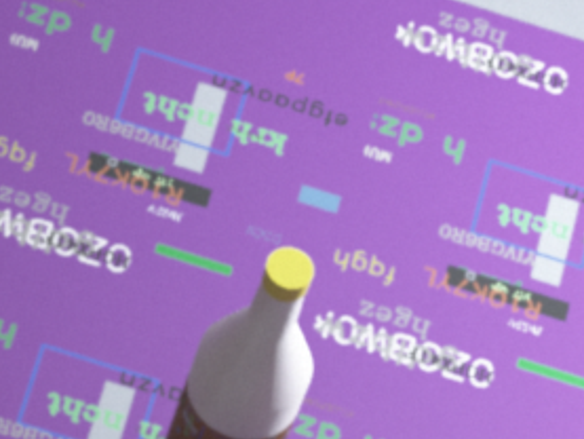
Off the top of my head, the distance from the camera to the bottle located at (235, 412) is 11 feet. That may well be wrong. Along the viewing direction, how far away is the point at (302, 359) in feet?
9.6 feet or so.
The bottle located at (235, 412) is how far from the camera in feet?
I'd say 9.6 feet.
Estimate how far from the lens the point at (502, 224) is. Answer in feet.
Approximately 10.7 feet.
